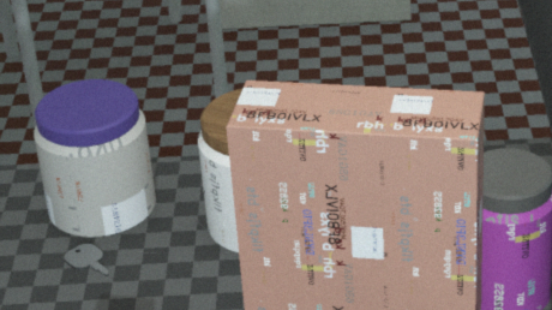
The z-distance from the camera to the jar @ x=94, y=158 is 1031 mm.
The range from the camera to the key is 1049 mm.
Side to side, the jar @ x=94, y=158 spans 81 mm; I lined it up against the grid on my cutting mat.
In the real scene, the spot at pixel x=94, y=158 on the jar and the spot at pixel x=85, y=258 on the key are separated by 79 mm, point to point.
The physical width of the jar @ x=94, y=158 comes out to 81 mm.
